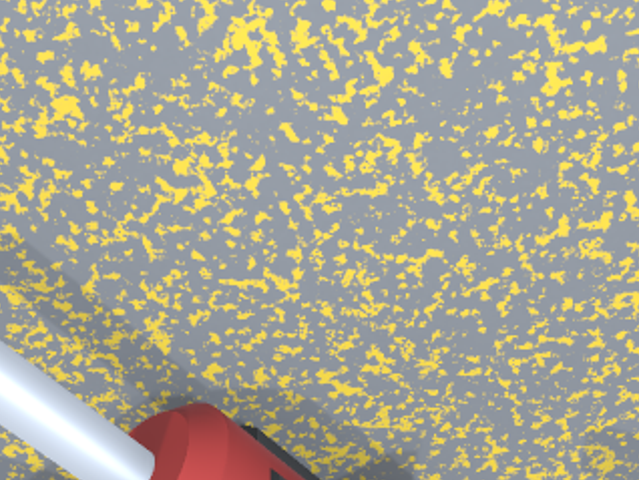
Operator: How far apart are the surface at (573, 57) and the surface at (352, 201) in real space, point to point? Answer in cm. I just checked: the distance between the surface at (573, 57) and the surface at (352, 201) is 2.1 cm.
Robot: 2.1 cm
